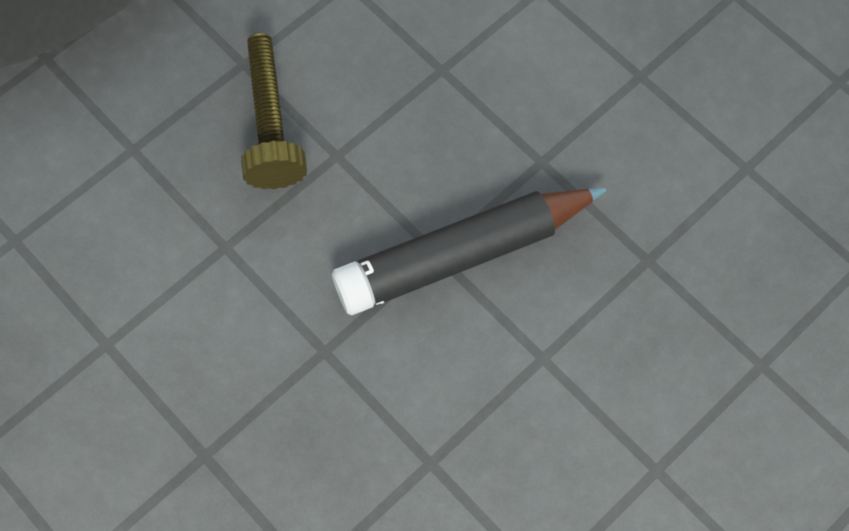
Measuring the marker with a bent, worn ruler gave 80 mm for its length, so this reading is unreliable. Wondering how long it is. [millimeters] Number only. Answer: 86
